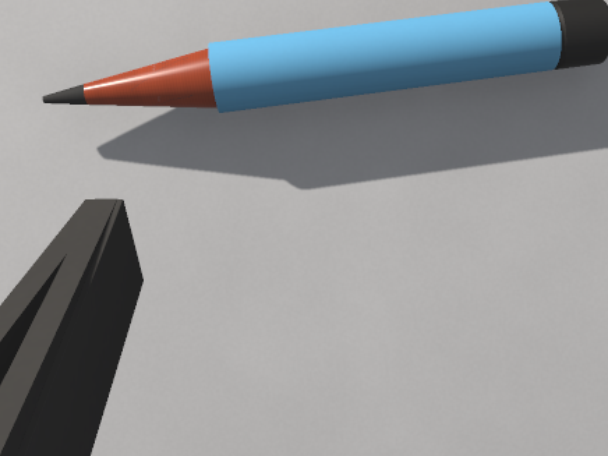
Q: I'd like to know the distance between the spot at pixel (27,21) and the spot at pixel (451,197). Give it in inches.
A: ~3.6 inches
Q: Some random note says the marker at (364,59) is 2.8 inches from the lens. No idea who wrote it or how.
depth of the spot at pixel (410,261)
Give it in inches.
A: ~5.9 inches
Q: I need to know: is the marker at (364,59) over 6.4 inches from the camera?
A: no
